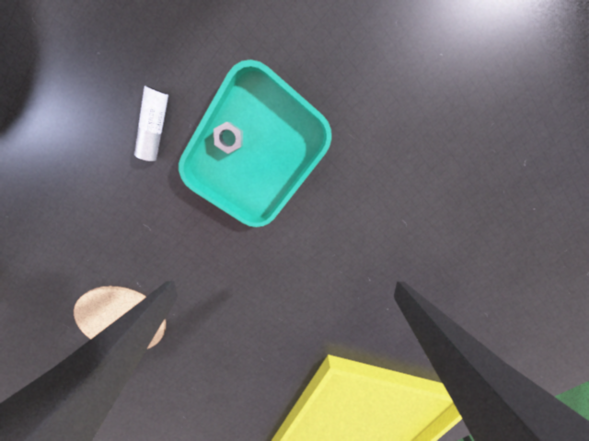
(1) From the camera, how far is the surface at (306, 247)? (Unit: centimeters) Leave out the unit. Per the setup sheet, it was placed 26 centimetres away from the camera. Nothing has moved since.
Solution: 26
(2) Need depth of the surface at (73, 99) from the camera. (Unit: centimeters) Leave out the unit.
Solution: 19
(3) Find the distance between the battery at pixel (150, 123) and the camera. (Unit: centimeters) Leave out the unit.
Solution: 19
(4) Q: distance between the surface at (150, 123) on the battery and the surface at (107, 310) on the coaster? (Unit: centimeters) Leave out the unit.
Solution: 24
